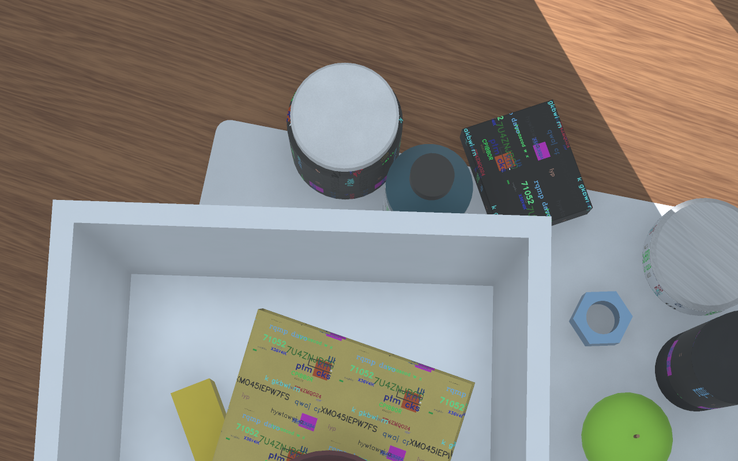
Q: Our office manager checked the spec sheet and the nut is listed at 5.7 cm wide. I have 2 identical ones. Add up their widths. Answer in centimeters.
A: 11.4
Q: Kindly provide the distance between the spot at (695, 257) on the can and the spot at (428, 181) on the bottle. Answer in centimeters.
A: 30.7
